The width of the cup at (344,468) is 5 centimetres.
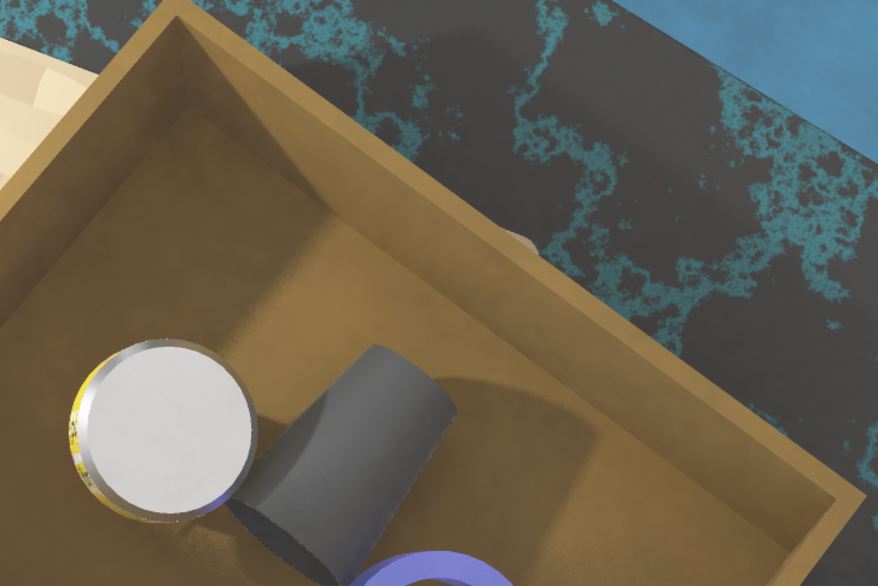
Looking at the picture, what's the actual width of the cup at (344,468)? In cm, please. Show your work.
True size ~ 5.0 cm (given)
No estimate is needed, so the answer is 5.0 cm.
